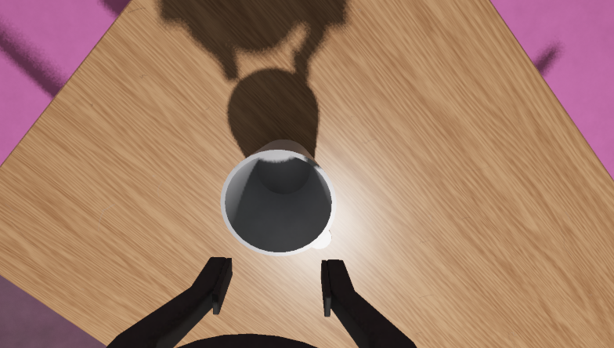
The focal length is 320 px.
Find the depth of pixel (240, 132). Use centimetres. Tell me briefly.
Pixel (240, 132) has a depth from the camera of 28.6 cm.

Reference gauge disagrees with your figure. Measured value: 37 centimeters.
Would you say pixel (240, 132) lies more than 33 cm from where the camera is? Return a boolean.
true

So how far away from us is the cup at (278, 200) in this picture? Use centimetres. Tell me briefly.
The depth at the cup at (278, 200) is 37.7 cm.

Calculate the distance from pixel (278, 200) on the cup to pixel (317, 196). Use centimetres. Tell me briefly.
Pixel (278, 200) on the cup and pixel (317, 196) are 6.3 cm apart.

